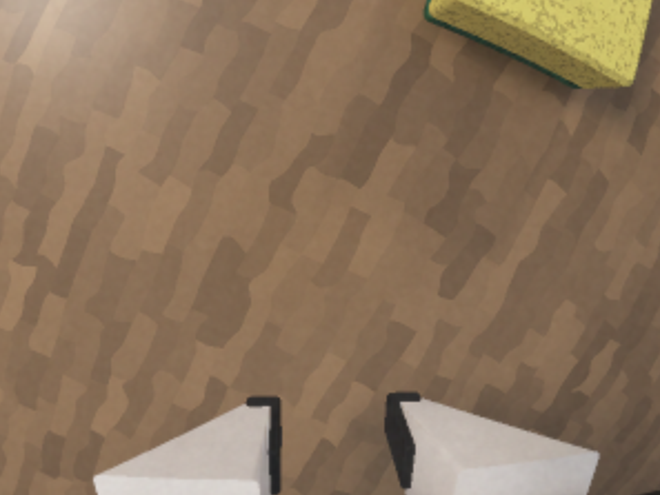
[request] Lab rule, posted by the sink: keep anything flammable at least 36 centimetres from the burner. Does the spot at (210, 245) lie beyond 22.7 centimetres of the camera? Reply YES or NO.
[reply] NO
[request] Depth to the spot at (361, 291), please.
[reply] ~18.3 centimetres
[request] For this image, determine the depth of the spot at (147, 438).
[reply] ~18.8 centimetres
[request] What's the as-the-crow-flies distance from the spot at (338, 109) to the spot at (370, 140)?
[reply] ~1.5 centimetres
